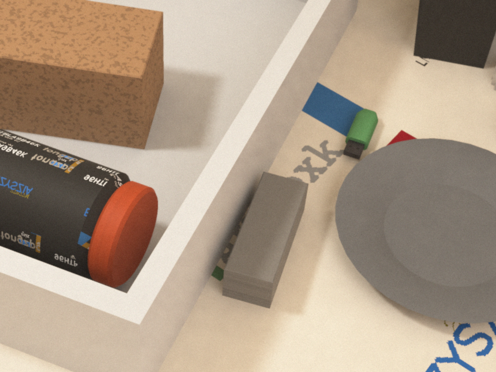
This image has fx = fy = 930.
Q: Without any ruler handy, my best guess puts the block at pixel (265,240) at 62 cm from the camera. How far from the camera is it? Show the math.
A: Actual span ≈ 3.2 cm
Edges: (239, 230), (290, 248)
Span in the image = √((290 - 239)² + (248 - 230)²) = 54 px
Distance = focal length × actual span / span in the image = 930 × 3.2 / 54 = 55.1 cm
